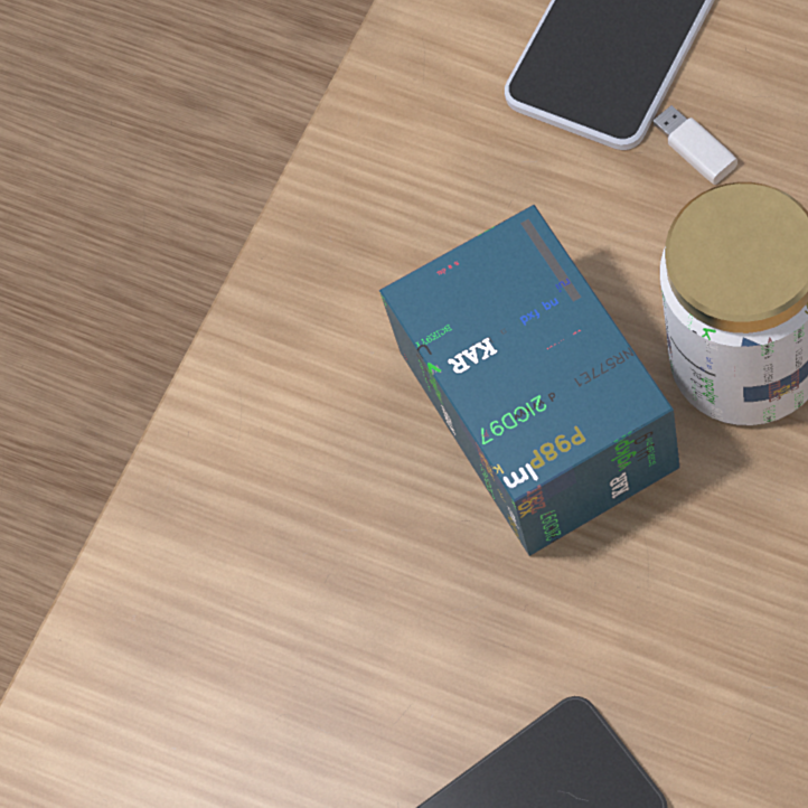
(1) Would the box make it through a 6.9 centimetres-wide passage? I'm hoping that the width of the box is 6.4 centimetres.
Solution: no
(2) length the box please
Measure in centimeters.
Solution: Approximately 13.1 centimetres.
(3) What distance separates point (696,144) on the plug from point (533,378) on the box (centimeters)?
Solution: Roughly 16.9 centimetres.
